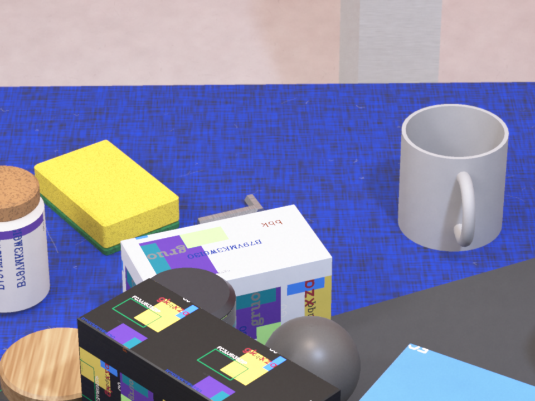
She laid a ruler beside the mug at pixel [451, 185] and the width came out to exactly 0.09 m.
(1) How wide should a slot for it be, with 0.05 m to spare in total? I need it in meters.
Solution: 0.14 m
